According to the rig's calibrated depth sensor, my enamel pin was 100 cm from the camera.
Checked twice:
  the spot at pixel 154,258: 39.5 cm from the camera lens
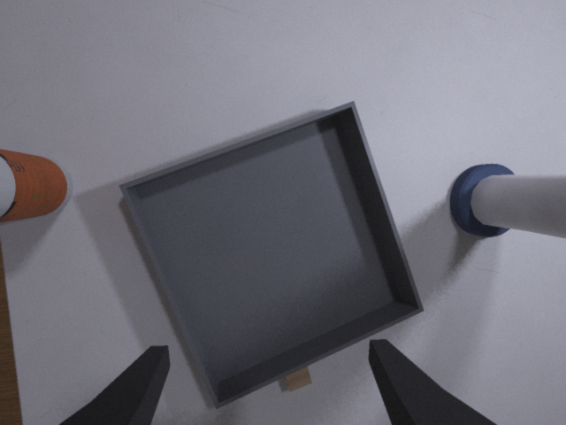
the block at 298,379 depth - 45.6 cm.
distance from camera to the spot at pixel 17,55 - 40.1 cm.
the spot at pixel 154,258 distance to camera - 39.5 cm.
